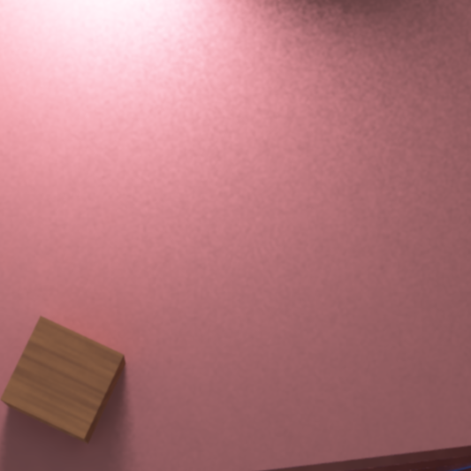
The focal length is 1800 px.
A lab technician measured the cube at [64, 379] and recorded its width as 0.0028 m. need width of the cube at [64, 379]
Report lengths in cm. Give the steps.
0.0028 m can't be right, so I'll go by the picture.
Depth ≈ 64.1 cm
Edge pixels: (19, 358), (108, 400)
Apparent span = √((108 − 19)² + (400 − 358)²) = 98 px
Physical span = depth × apparent span / focal length = 64.1 × 98 / 1800 = 3.5 cm
